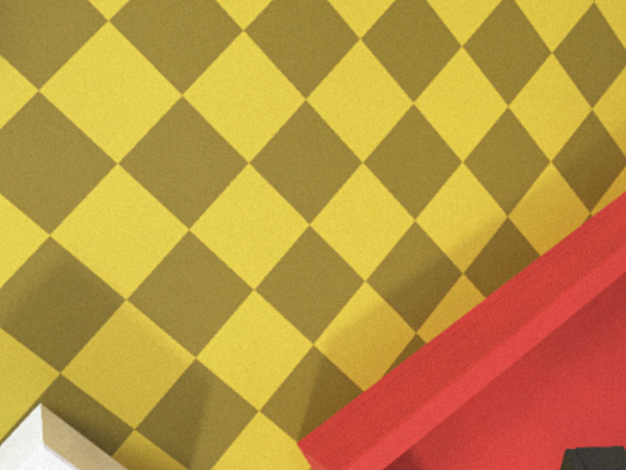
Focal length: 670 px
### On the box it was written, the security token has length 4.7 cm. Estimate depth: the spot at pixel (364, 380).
Looks like 21.8 cm.

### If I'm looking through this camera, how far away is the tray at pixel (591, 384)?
Roughly 25.3 cm.

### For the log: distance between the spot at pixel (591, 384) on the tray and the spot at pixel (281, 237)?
Around 13.7 cm, point to point.

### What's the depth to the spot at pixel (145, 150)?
I'd estimate 18.9 cm.

